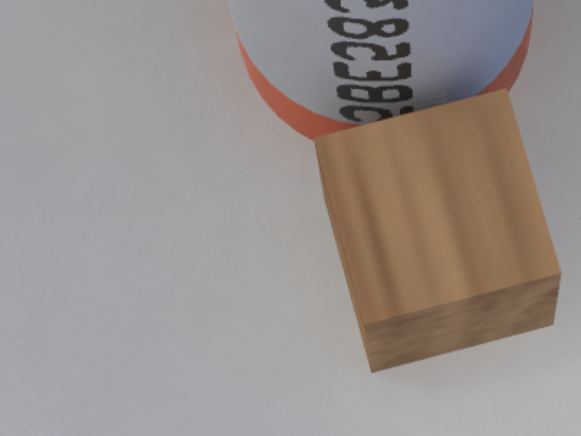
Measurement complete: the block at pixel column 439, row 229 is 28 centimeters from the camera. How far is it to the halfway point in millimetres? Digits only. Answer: 140
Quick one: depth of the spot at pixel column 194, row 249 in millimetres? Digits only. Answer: 306
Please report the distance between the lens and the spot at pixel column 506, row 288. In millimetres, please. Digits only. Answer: 278
